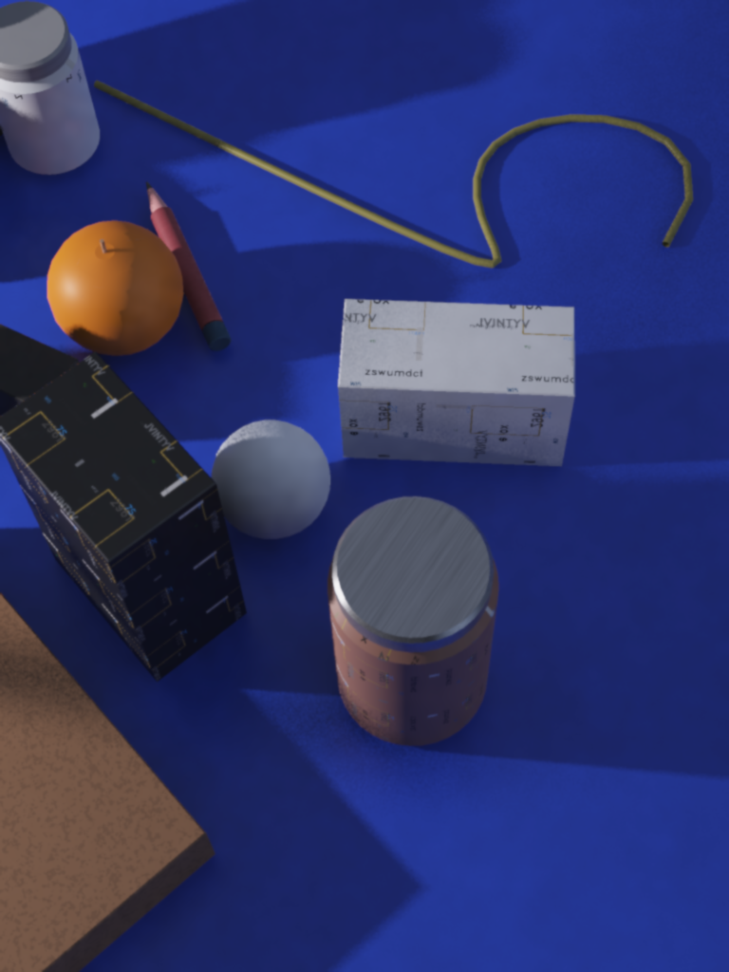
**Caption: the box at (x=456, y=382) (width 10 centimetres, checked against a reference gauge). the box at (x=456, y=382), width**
10 centimetres

